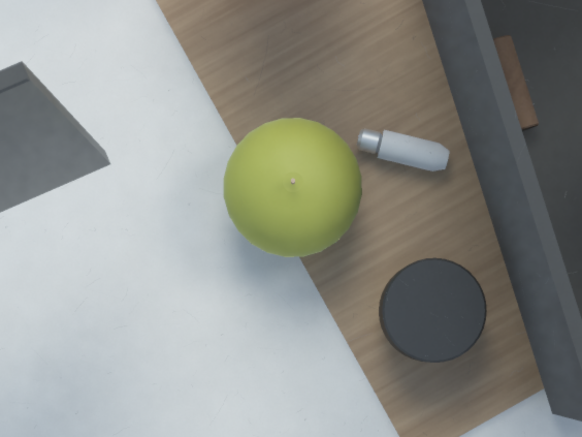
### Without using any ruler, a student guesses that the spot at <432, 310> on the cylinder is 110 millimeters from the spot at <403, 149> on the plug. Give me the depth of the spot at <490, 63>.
972 millimeters

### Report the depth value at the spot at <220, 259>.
1138 millimeters

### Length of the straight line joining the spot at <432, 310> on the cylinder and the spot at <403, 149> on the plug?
102 millimeters

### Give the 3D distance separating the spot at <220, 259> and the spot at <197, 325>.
42 millimeters

